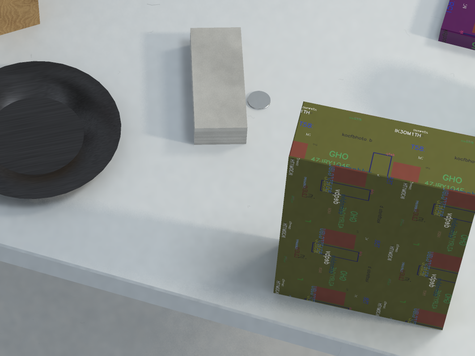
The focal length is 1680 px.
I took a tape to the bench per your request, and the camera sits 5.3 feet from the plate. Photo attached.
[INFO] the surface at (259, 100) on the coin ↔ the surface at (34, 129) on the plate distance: 0.7 feet
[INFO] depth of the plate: 5.3 feet
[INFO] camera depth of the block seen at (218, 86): 5.3 feet
